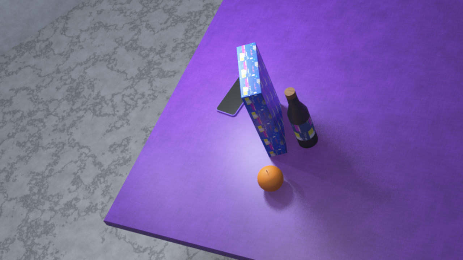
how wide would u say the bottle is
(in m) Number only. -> 0.06
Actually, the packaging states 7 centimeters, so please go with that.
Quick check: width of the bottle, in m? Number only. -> 0.07
